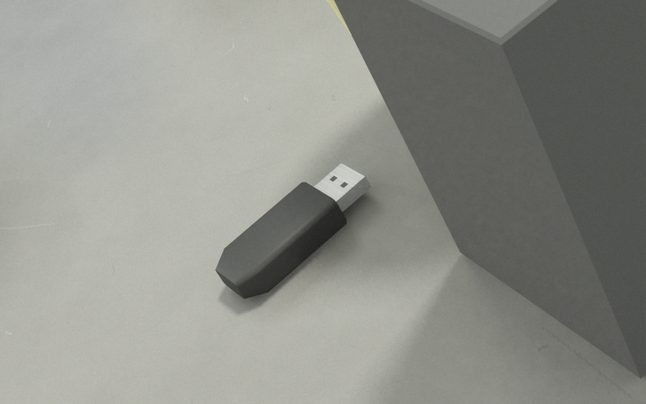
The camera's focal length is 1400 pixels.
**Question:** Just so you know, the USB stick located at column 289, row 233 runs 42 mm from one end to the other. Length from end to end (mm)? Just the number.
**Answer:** 42

